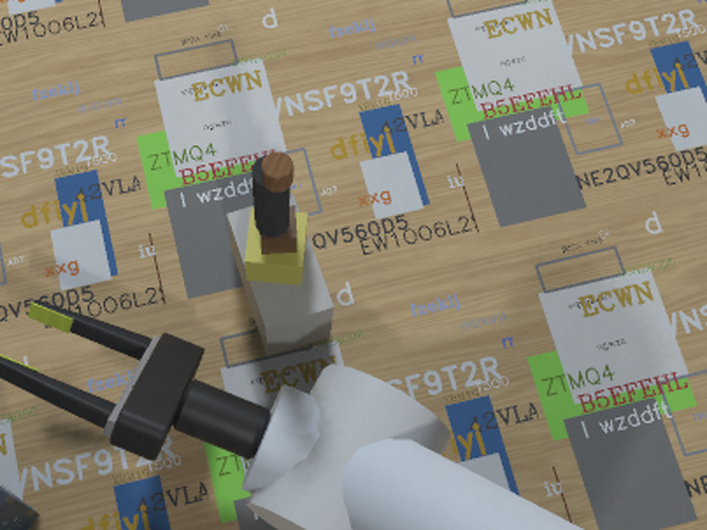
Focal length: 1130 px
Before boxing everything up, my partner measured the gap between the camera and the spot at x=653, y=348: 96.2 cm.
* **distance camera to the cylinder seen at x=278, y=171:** 71.2 cm.
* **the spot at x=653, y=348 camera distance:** 96.2 cm.
